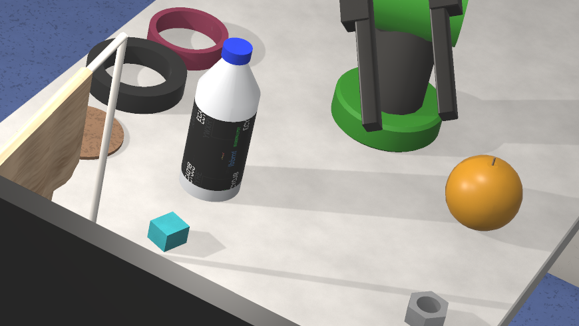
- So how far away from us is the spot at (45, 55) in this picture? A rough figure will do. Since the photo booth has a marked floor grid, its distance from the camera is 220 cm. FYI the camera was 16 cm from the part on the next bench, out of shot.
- Depth: 220 cm.
